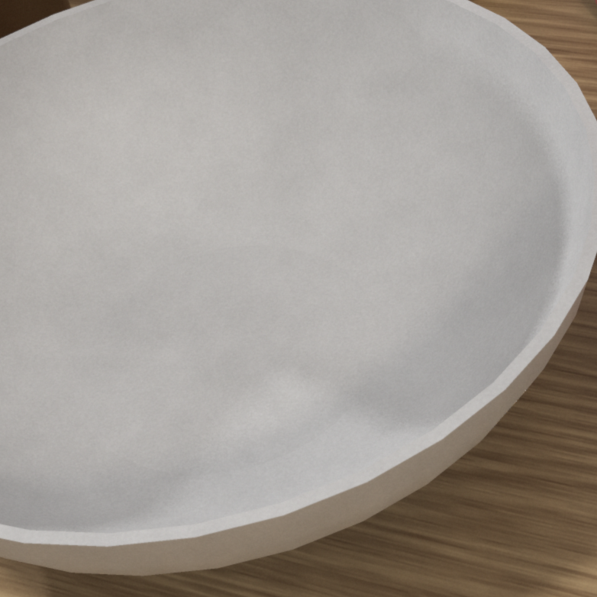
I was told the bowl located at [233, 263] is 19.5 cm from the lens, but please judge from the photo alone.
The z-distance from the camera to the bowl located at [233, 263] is 41.8 cm.
